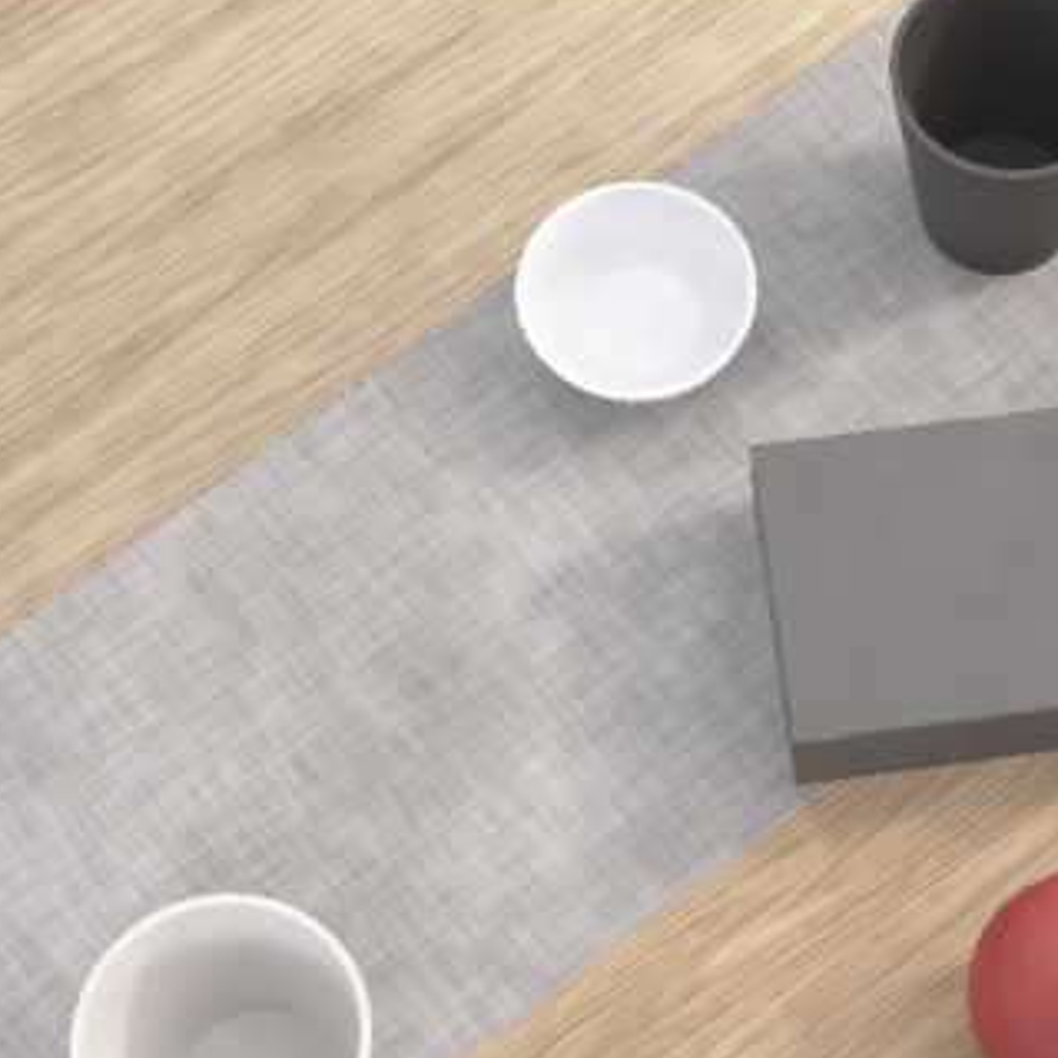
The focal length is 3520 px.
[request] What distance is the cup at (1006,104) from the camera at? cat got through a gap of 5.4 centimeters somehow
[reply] 127.8 centimeters
